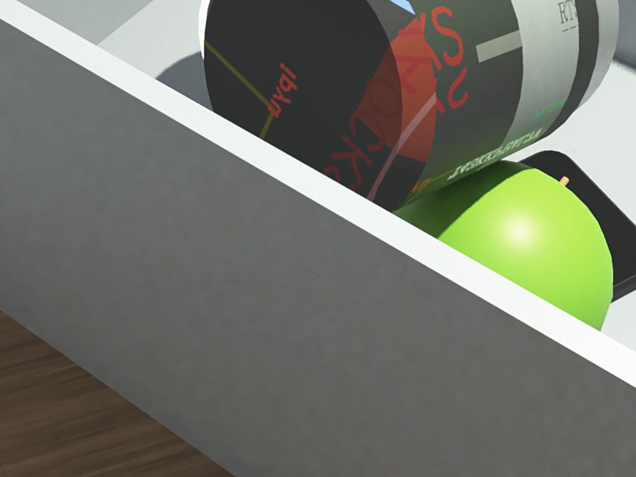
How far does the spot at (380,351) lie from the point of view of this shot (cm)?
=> roughly 28.8 cm
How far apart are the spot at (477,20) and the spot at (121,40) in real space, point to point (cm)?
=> roughly 25.6 cm
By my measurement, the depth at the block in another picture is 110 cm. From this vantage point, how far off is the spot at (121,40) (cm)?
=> roughly 53.6 cm
